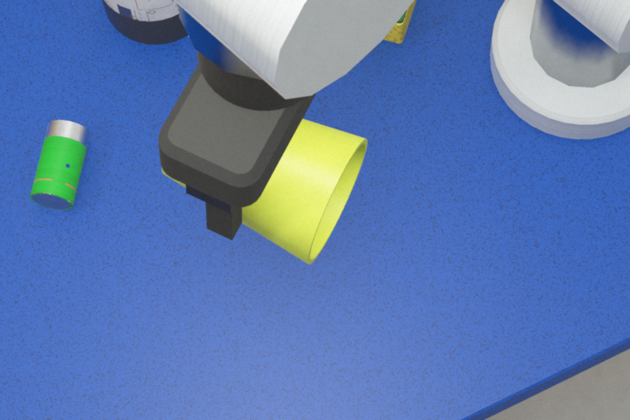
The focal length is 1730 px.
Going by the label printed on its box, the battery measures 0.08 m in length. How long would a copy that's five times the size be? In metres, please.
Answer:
0.4 m
